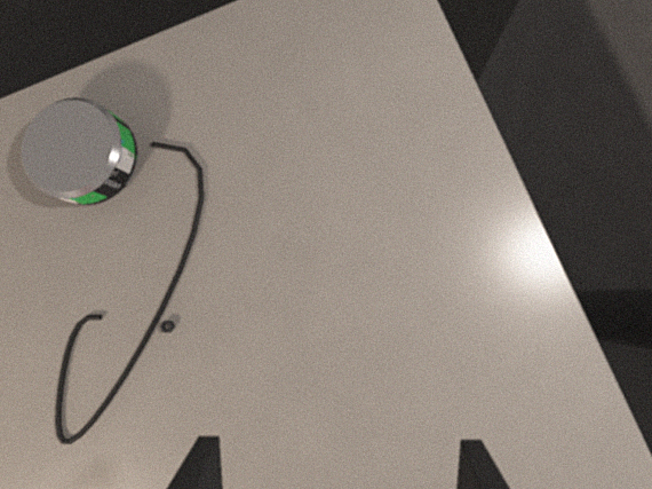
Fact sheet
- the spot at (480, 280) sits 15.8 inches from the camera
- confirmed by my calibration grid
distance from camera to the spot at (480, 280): 15.8 inches
